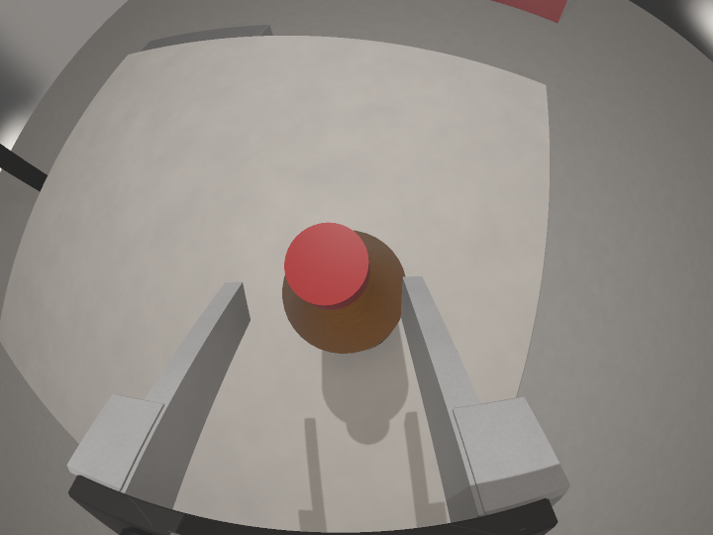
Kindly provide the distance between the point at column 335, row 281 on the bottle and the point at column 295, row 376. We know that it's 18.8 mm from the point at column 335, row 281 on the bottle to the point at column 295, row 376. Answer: I think there's been a mix-up: it looks like 18.8 centimeters, not 18.8 mm.
